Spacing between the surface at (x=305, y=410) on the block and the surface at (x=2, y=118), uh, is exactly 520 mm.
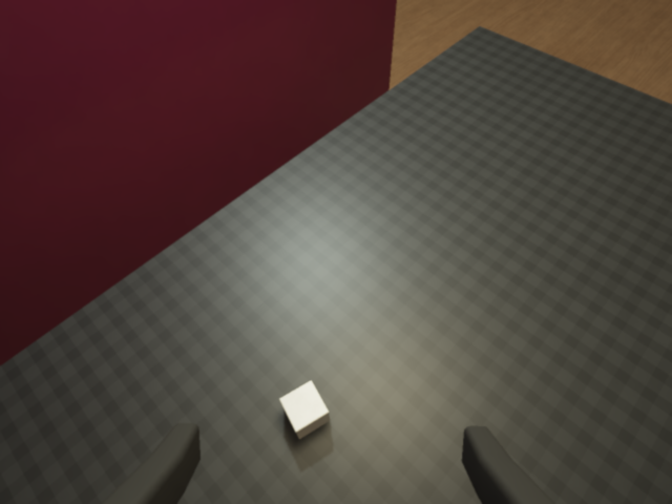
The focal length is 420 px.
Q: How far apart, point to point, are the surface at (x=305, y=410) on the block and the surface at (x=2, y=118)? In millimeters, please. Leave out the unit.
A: 520
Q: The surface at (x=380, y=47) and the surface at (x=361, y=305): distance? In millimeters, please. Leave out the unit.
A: 758
